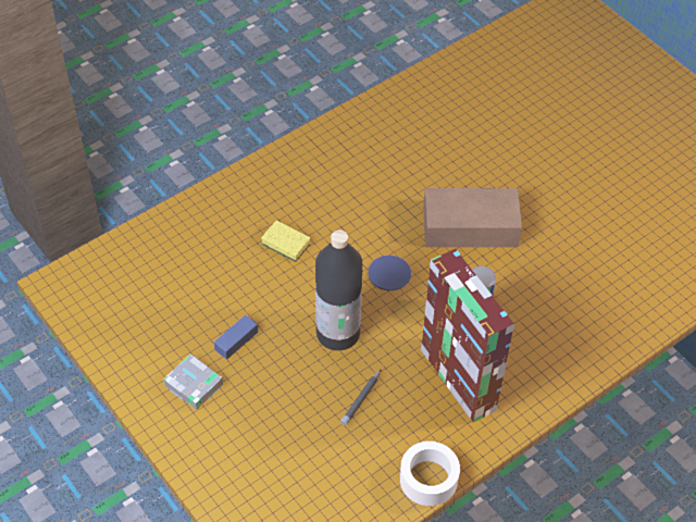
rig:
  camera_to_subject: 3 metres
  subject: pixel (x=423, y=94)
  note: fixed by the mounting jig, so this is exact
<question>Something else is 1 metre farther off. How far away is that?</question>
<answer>4 metres</answer>
